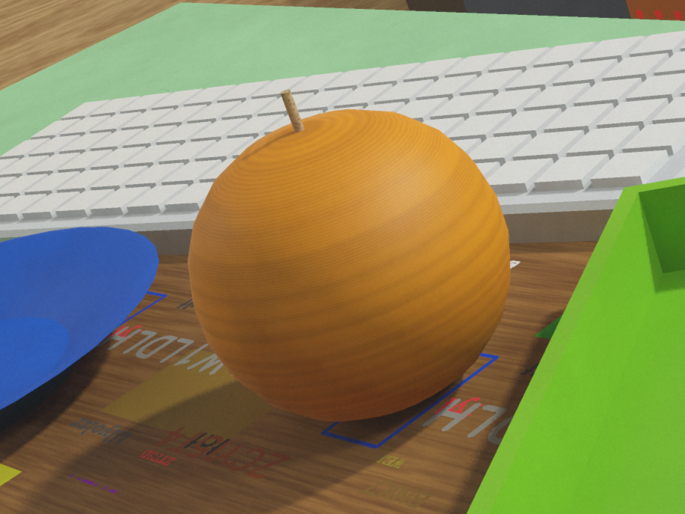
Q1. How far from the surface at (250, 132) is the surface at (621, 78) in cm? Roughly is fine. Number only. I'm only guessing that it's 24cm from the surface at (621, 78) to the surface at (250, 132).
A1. 15

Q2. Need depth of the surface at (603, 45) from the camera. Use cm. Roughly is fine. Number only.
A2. 60

